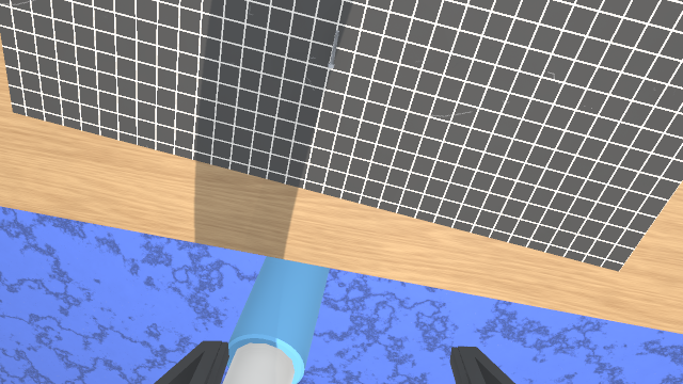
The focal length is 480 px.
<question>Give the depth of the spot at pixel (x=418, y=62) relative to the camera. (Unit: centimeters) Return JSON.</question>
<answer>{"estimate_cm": 35}</answer>
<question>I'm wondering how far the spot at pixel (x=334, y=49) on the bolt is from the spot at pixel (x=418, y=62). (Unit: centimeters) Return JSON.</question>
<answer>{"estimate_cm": 6}</answer>
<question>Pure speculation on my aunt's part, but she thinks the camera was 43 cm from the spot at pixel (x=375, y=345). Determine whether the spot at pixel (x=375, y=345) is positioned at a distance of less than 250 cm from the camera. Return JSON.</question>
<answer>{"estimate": true}</answer>
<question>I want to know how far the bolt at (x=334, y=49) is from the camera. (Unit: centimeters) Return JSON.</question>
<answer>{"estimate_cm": 35}</answer>
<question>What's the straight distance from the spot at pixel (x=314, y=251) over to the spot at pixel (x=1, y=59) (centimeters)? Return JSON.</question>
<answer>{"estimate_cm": 32}</answer>
